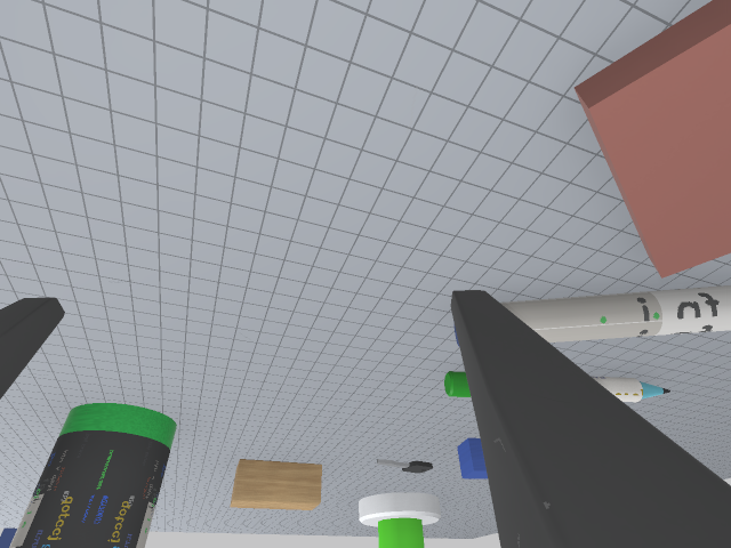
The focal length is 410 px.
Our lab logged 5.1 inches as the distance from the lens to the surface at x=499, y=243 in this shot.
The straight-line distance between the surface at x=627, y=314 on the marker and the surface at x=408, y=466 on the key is 9.4 inches.
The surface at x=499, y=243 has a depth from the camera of 5.1 inches.
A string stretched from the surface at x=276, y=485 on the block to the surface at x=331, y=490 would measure 4.5 inches.
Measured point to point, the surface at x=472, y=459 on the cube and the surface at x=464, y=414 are 1.9 inches apart.
